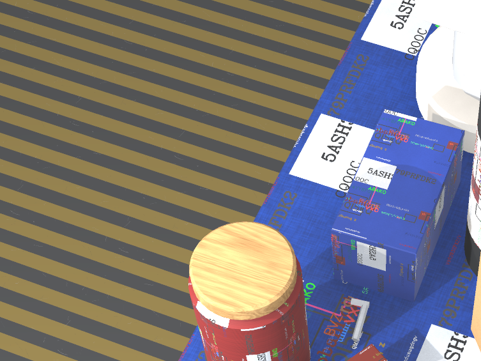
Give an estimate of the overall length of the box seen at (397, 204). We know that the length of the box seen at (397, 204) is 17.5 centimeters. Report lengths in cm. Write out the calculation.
Real span ≈ 17.5 cm (as stated)
So the length is 17.5 cm.
